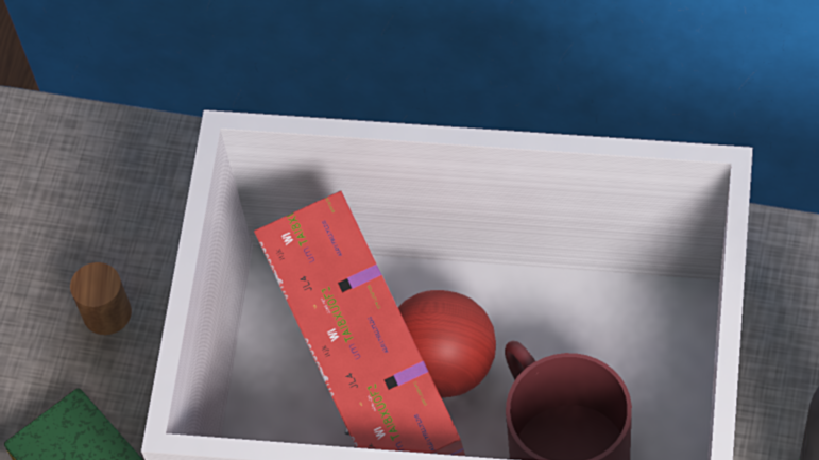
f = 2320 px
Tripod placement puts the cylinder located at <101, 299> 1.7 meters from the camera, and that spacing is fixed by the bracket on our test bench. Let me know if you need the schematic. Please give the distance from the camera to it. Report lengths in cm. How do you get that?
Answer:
Distance ≈ 170.0 cm (given)
There's nothing to calculate: the depth is 170.0 cm.
